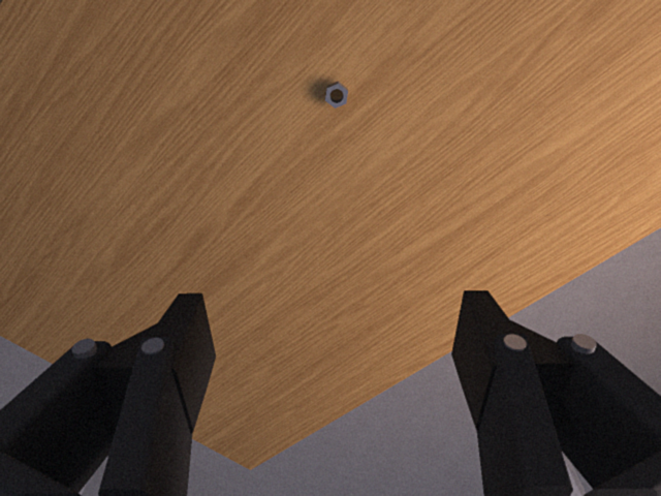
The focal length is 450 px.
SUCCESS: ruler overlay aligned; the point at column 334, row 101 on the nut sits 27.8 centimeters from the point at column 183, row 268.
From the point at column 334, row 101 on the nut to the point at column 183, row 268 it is 27.8 centimeters.
